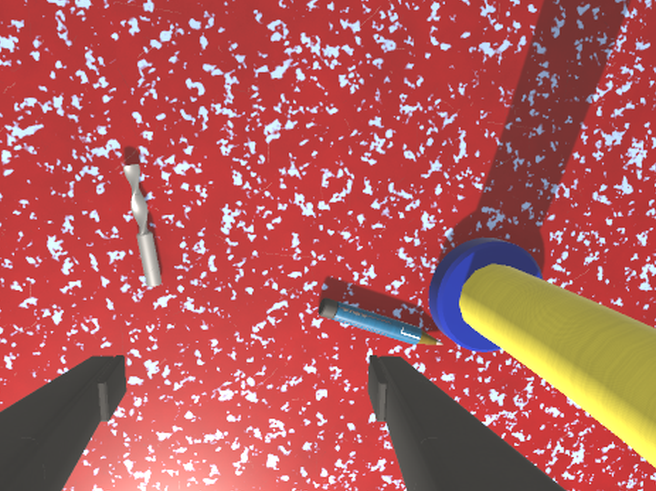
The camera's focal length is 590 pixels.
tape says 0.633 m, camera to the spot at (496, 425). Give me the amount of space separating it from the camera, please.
0.633 m.
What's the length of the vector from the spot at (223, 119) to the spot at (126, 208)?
Roughly 0.114 m.
